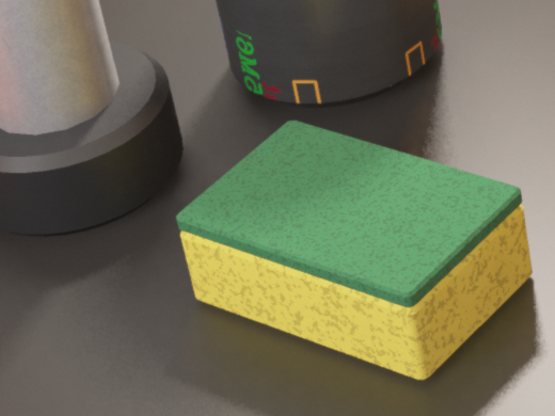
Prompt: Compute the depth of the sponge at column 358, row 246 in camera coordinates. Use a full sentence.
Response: The distance from the camera to the sponge at column 358, row 246 is 0.771 m.

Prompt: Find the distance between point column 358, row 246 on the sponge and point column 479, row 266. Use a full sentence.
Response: In the real scene, point column 358, row 246 on the sponge and point column 479, row 266 are separated by 0.039 m, point to point.

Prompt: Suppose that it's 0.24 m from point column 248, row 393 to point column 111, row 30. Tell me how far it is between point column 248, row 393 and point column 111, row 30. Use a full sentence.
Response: As the crow flies, point column 248, row 393 to point column 111, row 30 is 0.24 m.

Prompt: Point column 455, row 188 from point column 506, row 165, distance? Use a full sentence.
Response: A straight line from point column 455, row 188 to point column 506, row 165 would be 0.07 m long.

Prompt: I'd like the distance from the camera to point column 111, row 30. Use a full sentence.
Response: Along the camera's viewing axis, point column 111, row 30 is 0.947 m out.

